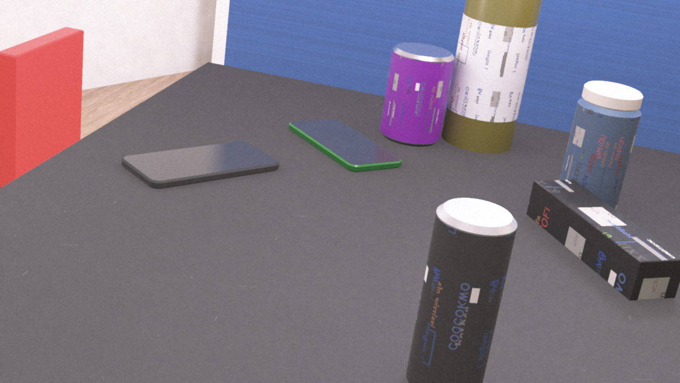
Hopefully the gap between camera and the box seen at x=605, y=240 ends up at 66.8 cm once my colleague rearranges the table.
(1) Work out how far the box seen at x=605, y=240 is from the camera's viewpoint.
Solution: 86.1 cm
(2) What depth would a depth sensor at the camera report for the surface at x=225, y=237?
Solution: 84.1 cm
